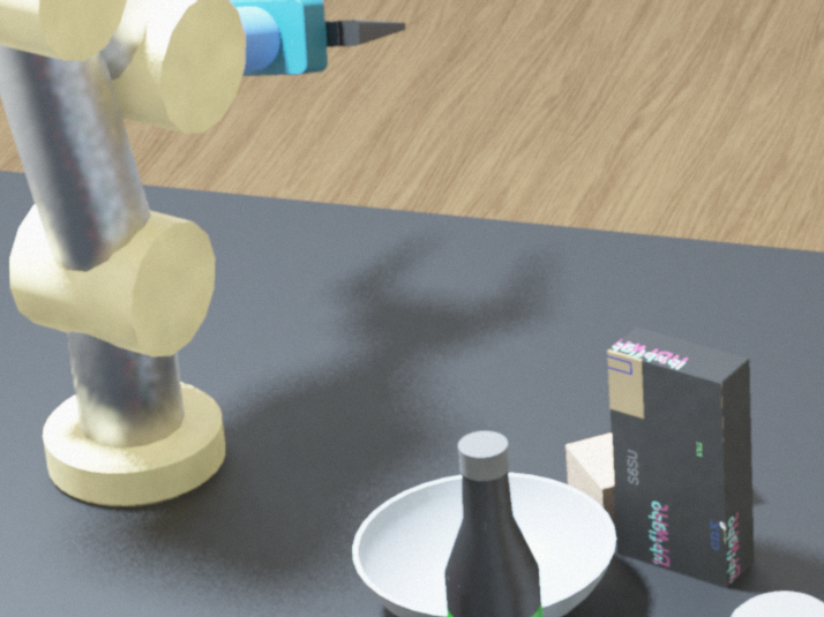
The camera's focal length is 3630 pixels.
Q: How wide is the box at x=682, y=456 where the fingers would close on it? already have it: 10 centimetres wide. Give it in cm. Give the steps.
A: Actual span = 10.0 cm (as stated)
There's nothing to calculate: the width is 10.0 cm.
